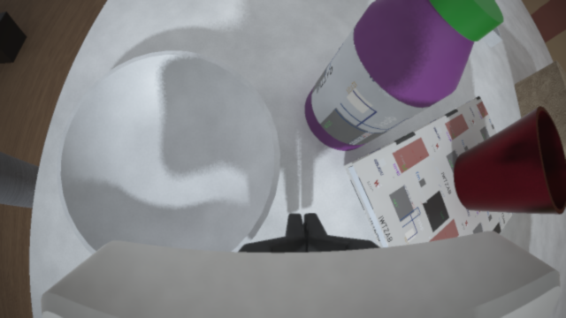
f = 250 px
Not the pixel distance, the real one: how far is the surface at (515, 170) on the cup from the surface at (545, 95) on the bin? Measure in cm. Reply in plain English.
The distance from the surface at (515, 170) on the cup to the surface at (545, 95) on the bin is 25.4 cm.

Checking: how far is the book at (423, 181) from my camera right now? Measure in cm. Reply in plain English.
The z-distance from the camera to the book at (423, 181) is 15.9 cm.

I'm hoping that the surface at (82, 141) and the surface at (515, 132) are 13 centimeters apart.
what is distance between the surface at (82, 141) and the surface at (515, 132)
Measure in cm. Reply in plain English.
Measured in 3D, the distance from the surface at (82, 141) to the surface at (515, 132) is 26 cm.

